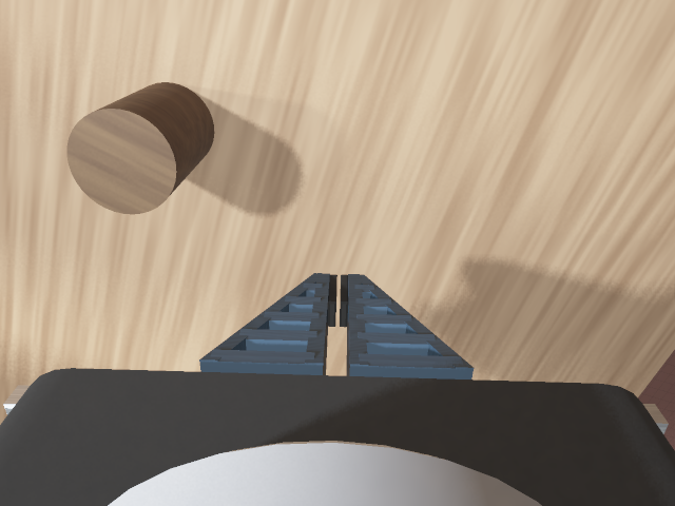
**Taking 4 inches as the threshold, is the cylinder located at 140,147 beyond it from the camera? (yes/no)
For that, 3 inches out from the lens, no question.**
no

